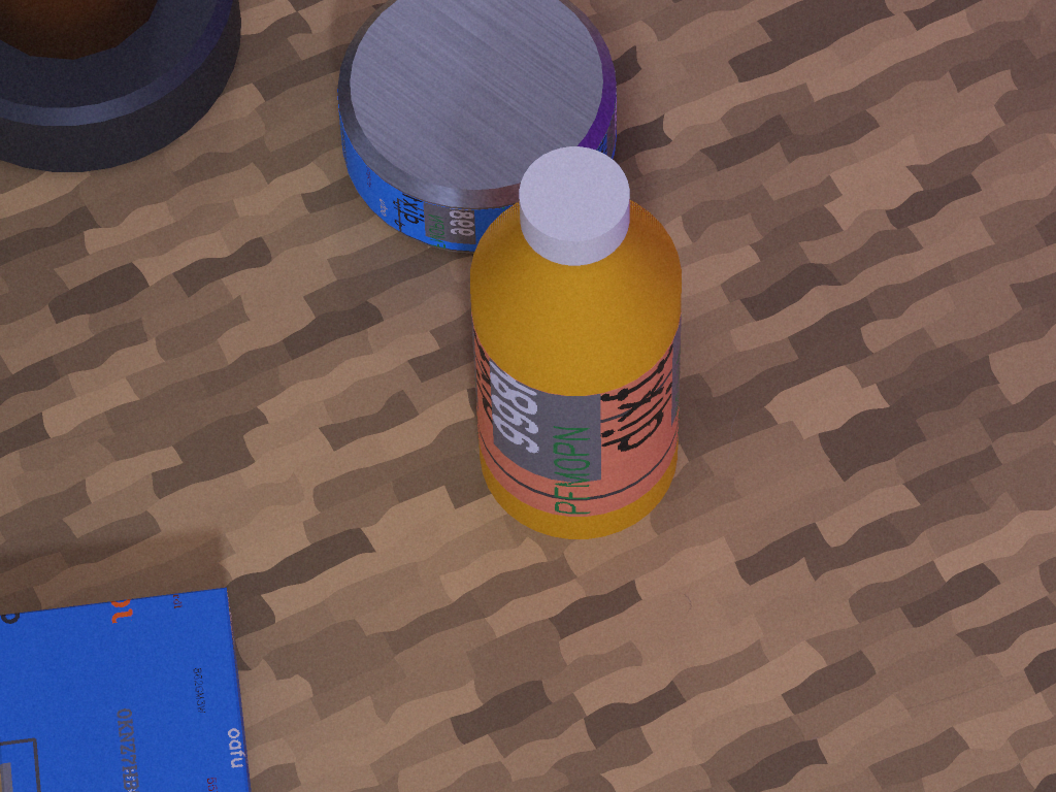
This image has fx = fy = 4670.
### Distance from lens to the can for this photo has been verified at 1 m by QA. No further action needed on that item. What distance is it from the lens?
1 m.

